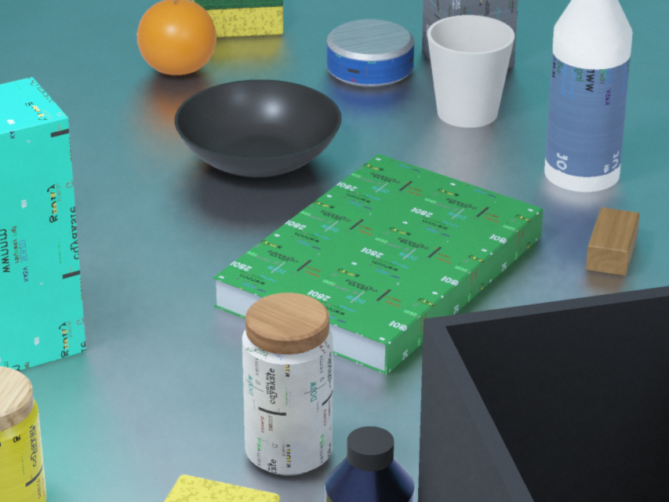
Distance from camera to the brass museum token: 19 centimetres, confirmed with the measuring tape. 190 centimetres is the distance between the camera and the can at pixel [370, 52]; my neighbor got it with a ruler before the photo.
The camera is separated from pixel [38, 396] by 150 centimetres.
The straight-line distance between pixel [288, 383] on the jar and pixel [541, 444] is 20 centimetres.
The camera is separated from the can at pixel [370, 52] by 190 centimetres.
